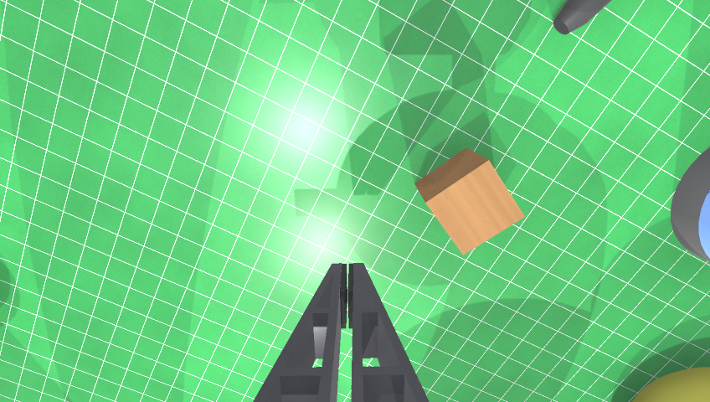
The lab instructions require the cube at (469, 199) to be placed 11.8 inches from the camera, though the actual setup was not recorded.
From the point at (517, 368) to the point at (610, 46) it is 6.9 inches.
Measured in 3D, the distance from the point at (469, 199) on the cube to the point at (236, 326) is 5.7 inches.
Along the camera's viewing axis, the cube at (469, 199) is 5.5 inches out.
